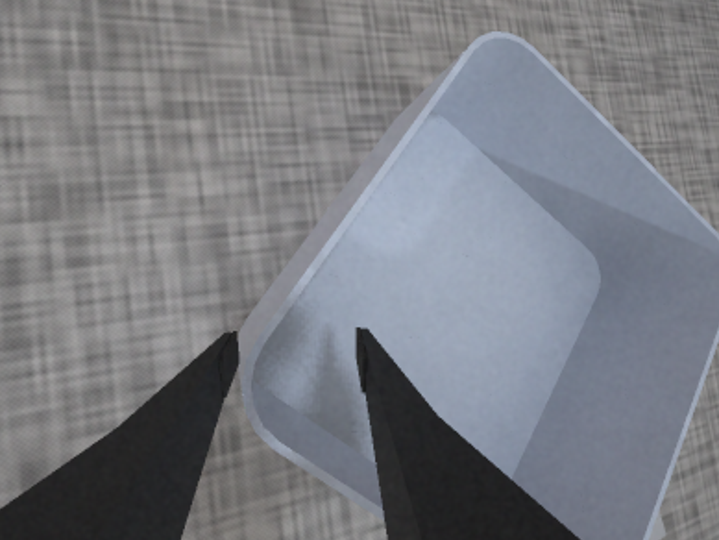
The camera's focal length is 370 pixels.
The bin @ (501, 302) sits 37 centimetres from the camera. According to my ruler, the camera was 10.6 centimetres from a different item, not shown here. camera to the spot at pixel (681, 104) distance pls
48.6 centimetres
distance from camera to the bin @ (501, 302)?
37 centimetres
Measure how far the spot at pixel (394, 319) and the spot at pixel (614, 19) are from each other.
46.5 centimetres
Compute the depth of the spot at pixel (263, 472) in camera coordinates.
29 centimetres
